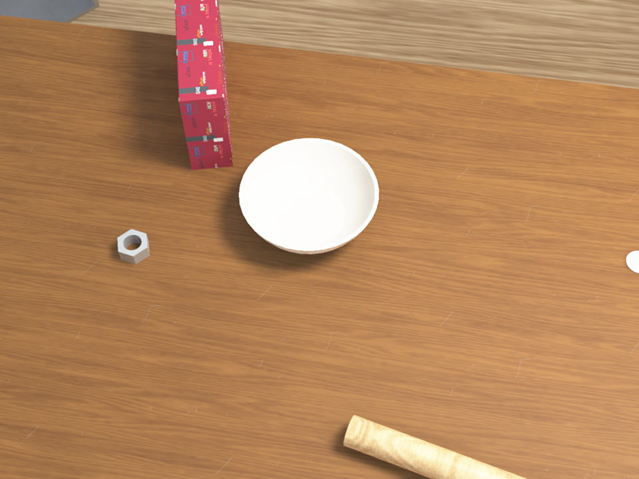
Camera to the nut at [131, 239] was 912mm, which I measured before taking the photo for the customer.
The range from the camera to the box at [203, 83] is 891mm.
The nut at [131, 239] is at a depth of 912mm.
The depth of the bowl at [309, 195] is 941mm.
